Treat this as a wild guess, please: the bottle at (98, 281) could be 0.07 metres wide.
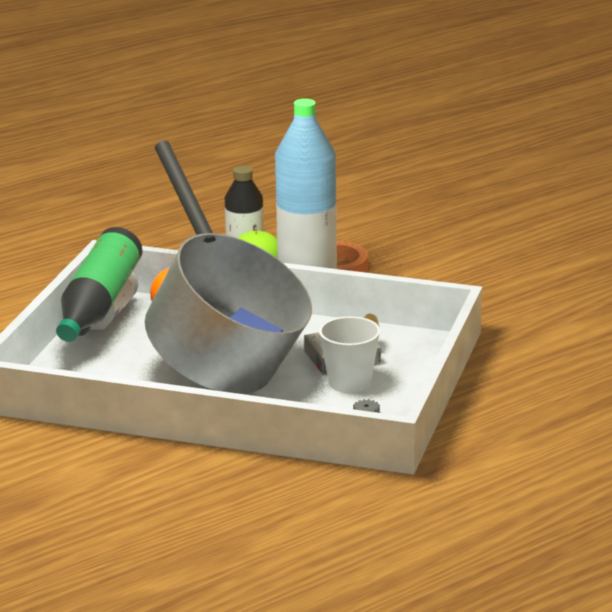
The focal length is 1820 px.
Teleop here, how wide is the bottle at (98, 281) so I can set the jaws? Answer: Maybe 0.06 metres.
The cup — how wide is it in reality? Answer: It's about 0.07 metres across.
